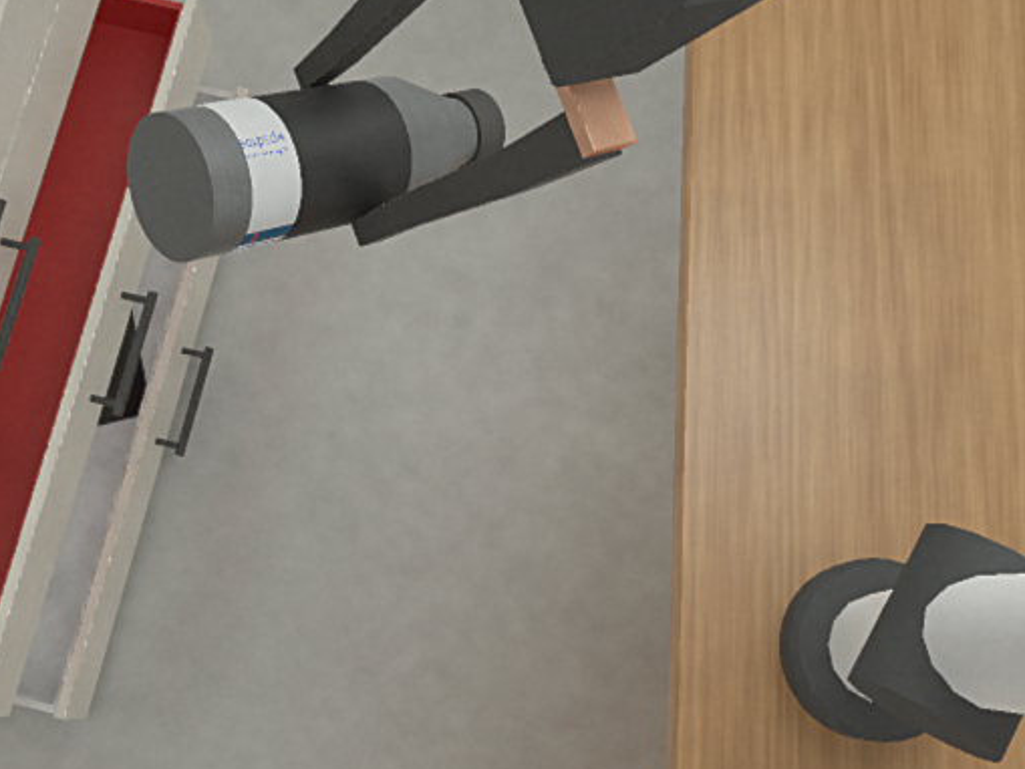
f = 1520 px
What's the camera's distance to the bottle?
Seen from the camera, the bottle lies at a depth of 49.6 cm.
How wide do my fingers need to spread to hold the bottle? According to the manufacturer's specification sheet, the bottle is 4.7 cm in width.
For the bottle, the width is 4.7 cm.
